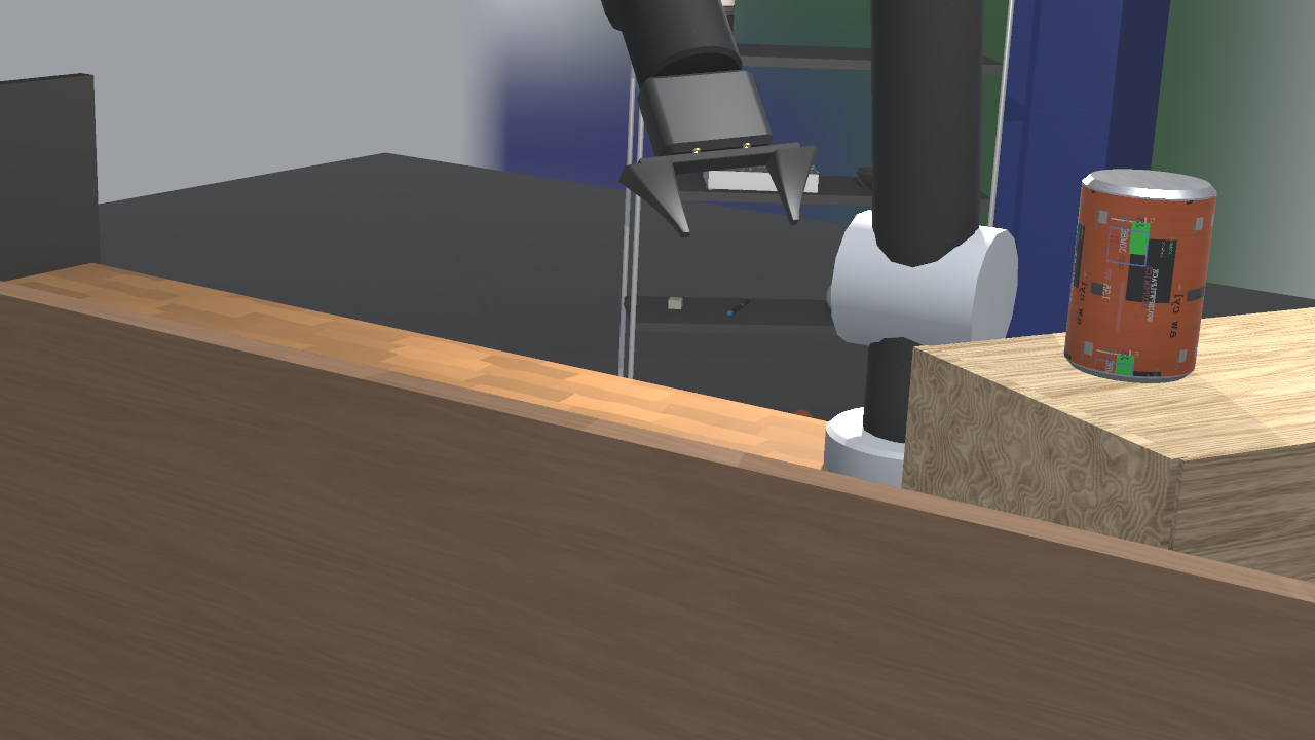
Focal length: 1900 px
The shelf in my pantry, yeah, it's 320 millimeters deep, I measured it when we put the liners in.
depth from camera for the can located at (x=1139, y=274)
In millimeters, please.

1048 millimeters.

